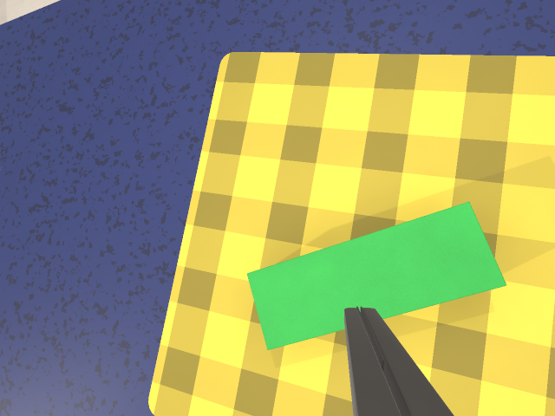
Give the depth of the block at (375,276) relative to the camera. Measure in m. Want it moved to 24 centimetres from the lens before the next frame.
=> 0.187
